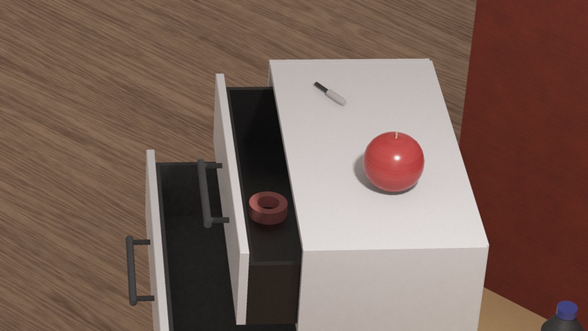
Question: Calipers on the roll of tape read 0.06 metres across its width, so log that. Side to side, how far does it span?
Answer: 0.06 metres

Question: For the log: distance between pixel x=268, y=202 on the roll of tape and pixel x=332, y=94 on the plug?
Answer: 0.2 metres

